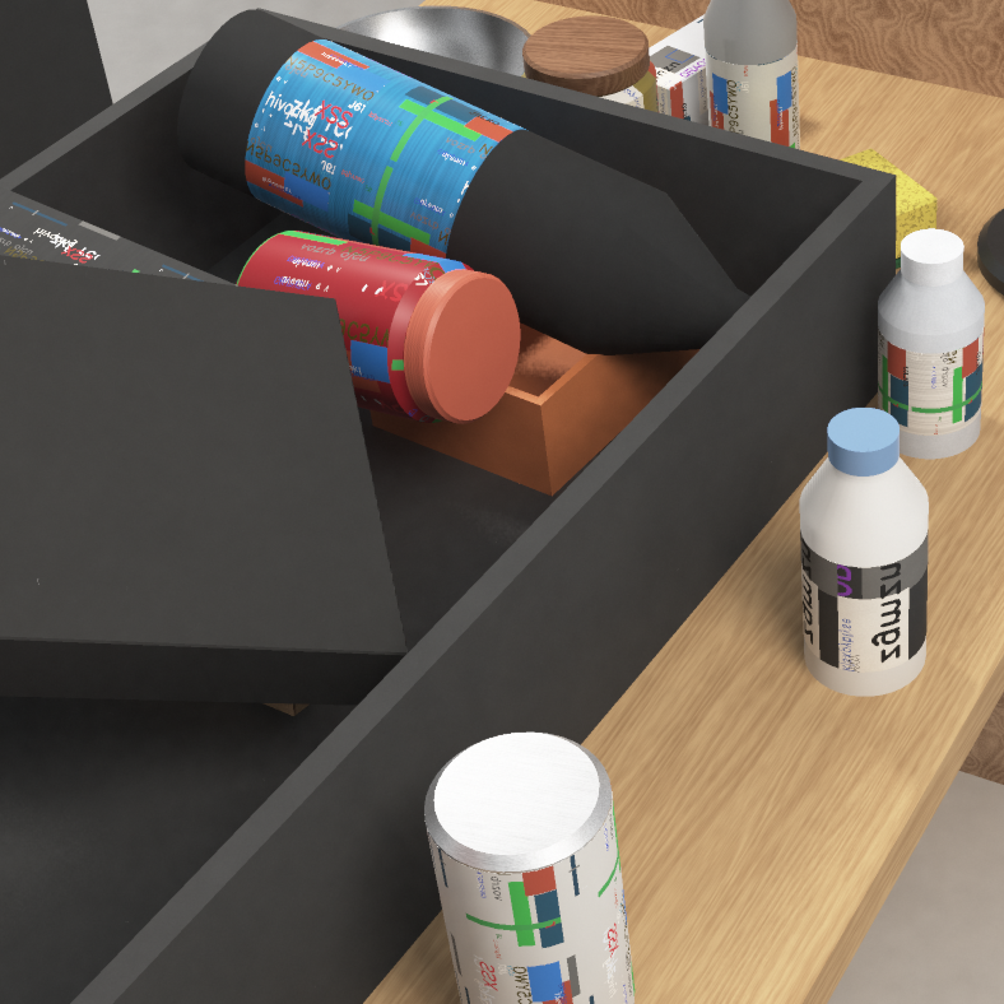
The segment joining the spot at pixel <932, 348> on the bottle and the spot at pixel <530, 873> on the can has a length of 0.399 m.
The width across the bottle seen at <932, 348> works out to 0.05 m.
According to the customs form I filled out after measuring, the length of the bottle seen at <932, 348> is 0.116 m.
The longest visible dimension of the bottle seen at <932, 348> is 0.116 m.
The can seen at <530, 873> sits 0.755 m from the camera.
